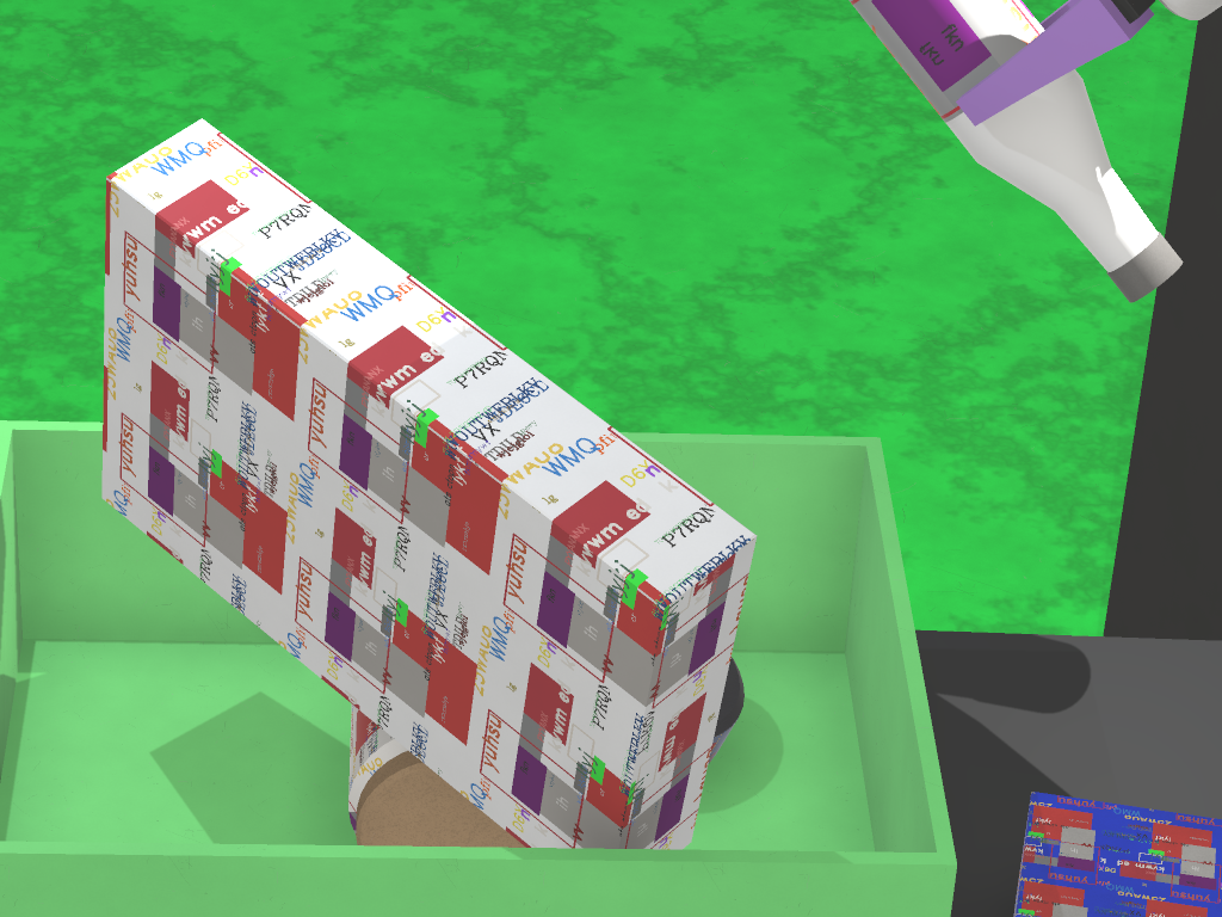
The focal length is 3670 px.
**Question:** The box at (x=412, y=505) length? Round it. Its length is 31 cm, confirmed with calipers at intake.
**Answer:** It's 31 cm, as stated.

